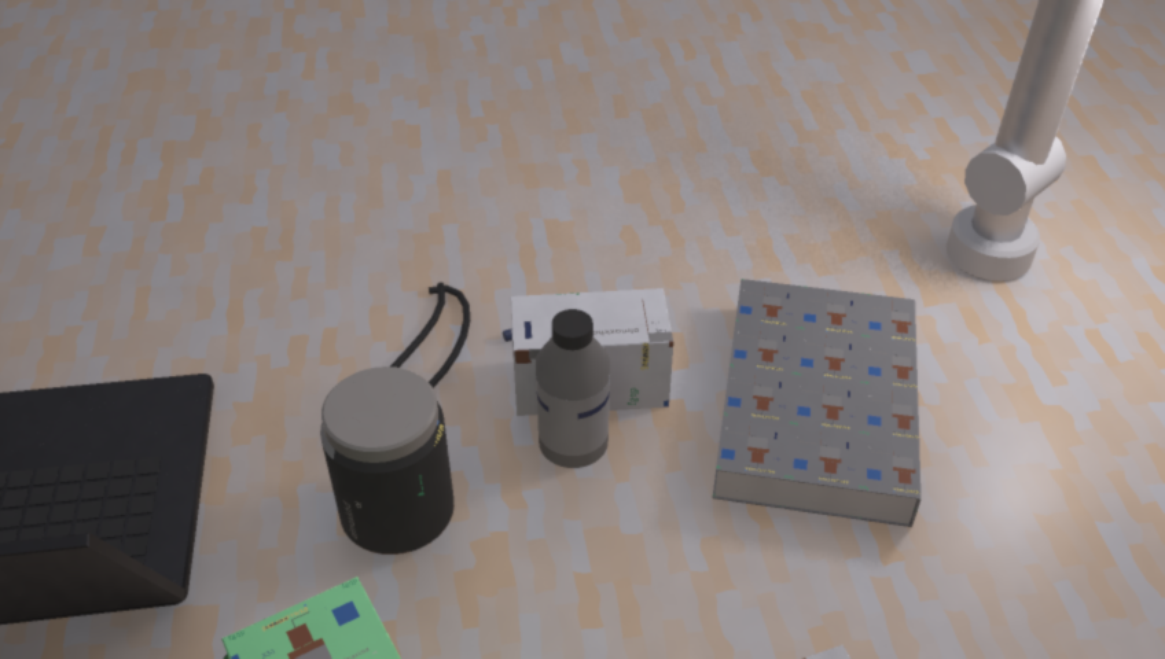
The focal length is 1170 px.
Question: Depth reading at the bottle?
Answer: About 85.3cm from the camera.

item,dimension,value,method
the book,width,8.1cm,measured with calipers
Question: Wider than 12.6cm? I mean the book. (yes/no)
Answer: no

